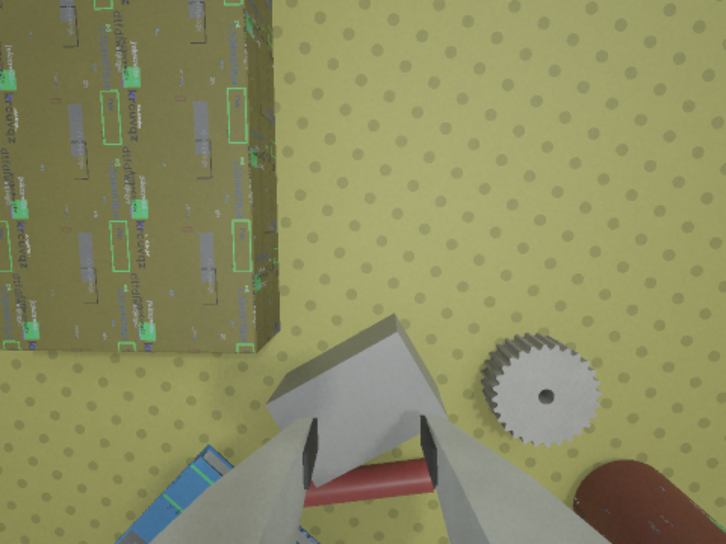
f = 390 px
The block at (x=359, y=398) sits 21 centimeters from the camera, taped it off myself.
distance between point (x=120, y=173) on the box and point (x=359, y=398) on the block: 17 centimeters.
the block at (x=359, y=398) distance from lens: 21 centimeters.
